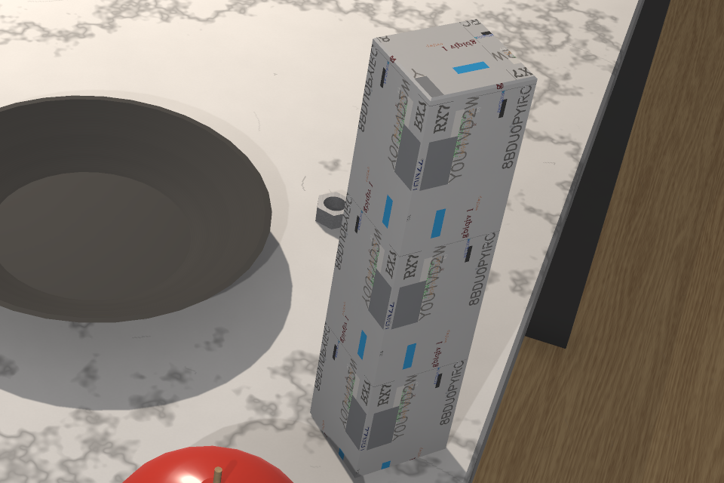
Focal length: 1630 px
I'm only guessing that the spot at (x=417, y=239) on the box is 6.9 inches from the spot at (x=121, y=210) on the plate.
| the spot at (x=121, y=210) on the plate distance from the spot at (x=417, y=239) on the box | 8.7 inches. |
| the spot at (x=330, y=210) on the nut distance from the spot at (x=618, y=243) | 44.3 inches. |
